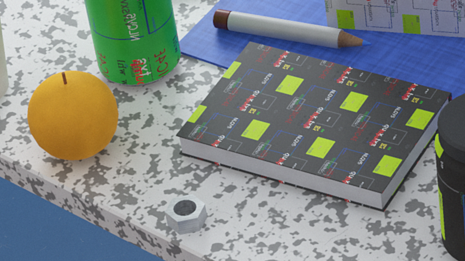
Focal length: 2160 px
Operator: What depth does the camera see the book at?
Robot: 1.59 meters
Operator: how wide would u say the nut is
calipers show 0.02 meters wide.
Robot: 0.02 meters
